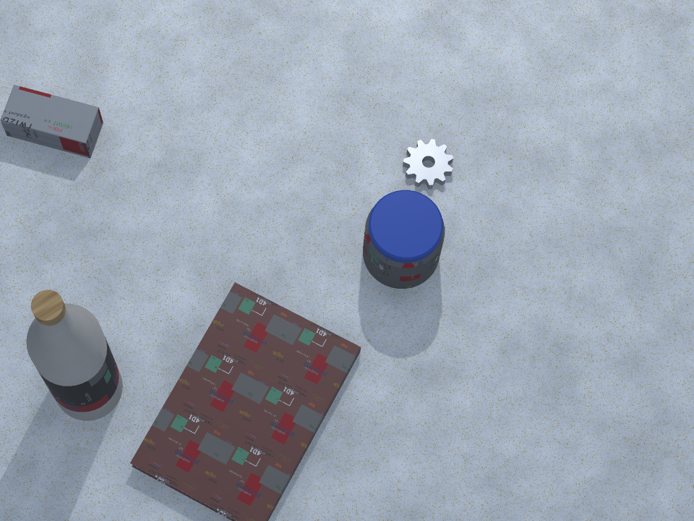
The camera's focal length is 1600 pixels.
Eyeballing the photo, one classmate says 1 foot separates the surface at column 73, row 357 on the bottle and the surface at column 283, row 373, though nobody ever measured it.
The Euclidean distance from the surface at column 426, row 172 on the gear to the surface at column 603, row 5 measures 1 foot.
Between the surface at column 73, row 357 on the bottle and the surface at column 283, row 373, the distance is 0.9 feet.
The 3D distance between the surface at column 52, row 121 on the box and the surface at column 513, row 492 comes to 2.2 feet.
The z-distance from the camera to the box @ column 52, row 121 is 5.9 feet.
